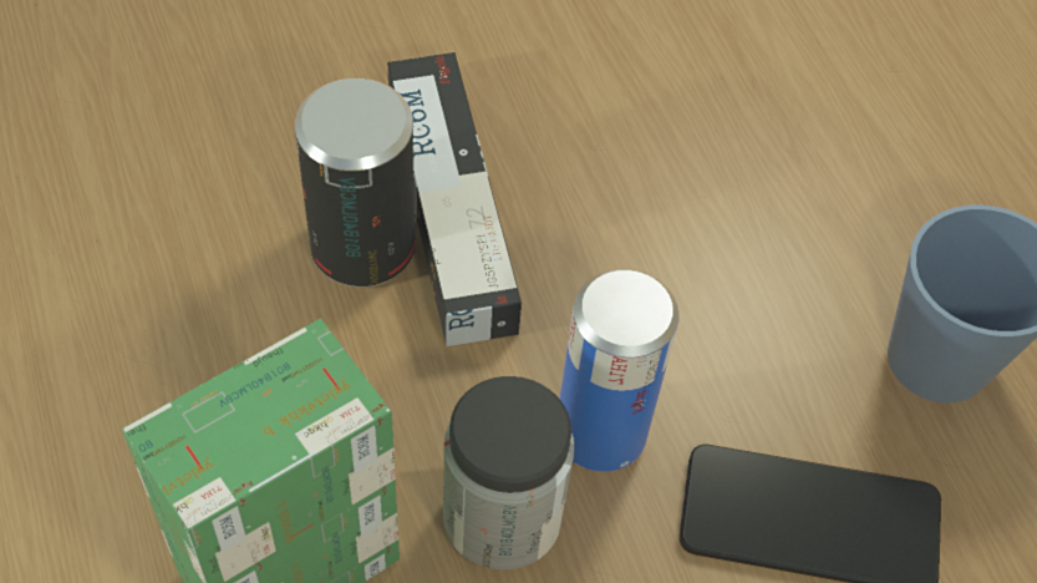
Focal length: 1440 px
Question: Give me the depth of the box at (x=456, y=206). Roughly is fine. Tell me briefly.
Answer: That's 0.88 m.

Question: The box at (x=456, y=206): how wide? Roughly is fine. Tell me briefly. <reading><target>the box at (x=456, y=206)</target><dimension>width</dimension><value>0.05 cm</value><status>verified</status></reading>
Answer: Roughly 0.05 m. The 0.05 cm figure must have the wrong number or unit.

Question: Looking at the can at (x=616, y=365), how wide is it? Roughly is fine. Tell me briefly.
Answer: Approximately 0.05 m.

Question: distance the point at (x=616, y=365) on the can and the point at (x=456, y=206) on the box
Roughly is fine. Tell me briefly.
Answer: About 0.2 m.

